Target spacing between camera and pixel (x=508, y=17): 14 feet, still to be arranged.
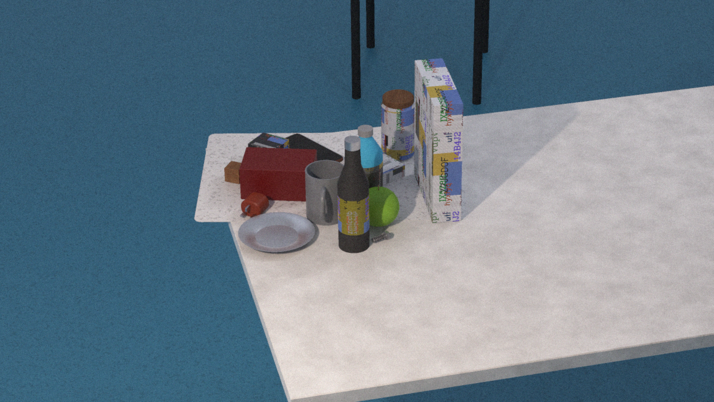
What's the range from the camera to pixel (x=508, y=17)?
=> about 19 feet
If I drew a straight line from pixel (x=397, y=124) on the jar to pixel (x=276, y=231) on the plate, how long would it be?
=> about 1.3 feet
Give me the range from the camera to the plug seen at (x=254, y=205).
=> about 10.8 feet
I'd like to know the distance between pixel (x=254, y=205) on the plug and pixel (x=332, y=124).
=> about 6.1 feet
